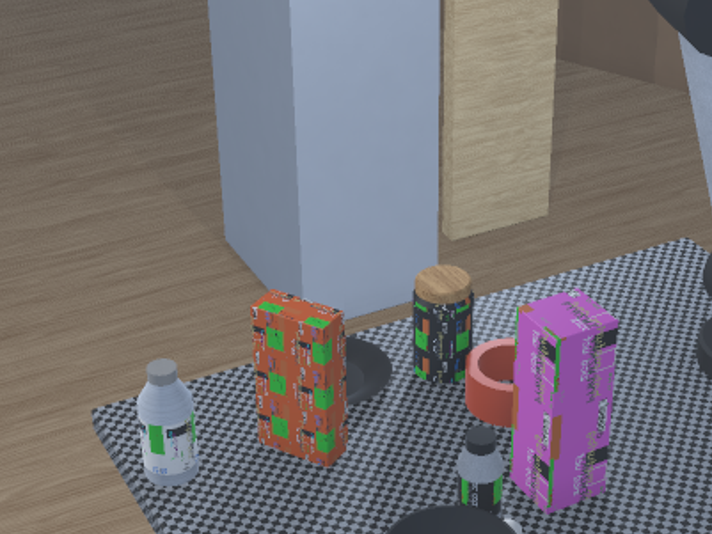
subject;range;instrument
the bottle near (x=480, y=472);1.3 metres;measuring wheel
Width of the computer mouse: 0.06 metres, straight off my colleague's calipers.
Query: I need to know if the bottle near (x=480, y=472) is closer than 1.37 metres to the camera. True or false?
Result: true
